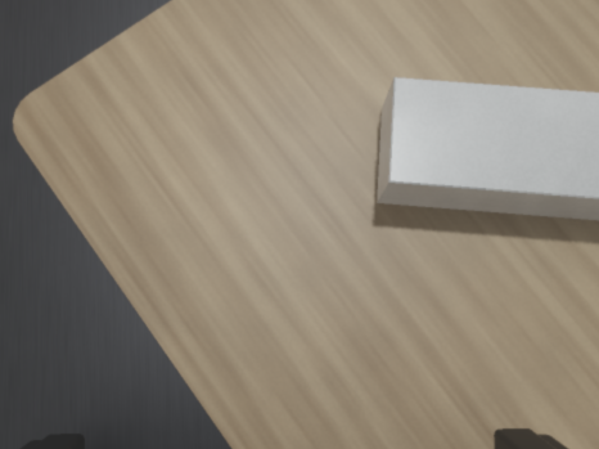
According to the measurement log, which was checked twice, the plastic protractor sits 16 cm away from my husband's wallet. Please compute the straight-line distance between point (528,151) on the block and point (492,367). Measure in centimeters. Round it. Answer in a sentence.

The segment joining point (528,151) on the block and point (492,367) has a length of 6 cm.

